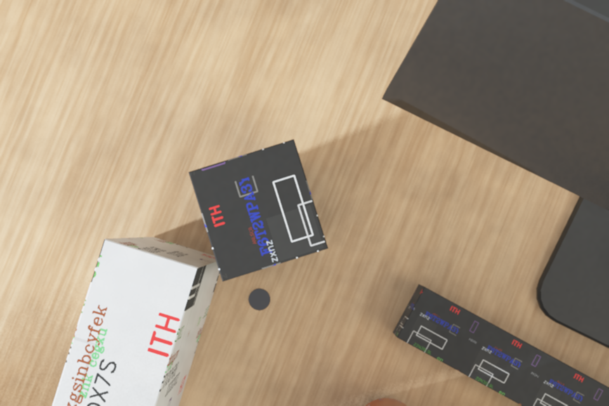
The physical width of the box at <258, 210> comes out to 6.9 centimeters.
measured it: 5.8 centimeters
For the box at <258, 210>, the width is 5.8 centimeters.
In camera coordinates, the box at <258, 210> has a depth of 52.8 centimeters.
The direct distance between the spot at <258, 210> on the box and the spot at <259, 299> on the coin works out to 17.7 centimeters.
